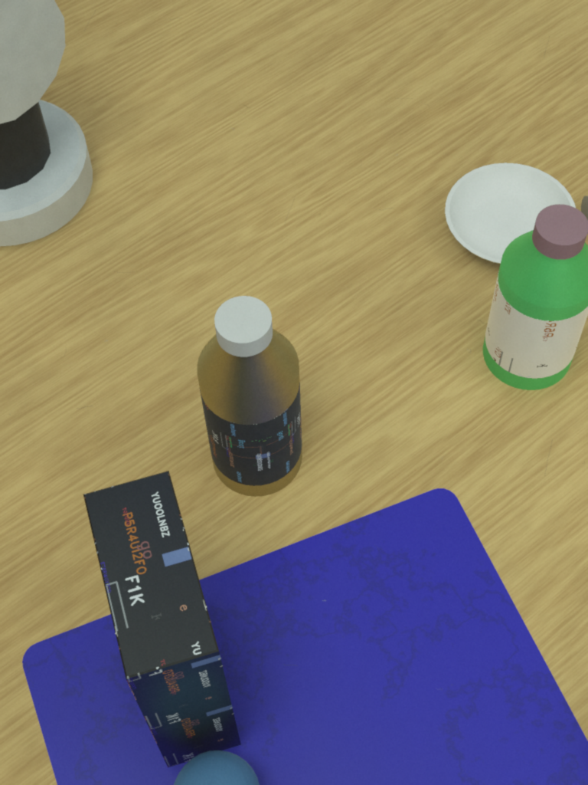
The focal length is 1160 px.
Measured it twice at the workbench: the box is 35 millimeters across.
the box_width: 35 millimeters
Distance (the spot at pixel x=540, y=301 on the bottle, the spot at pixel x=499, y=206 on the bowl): 147 millimeters
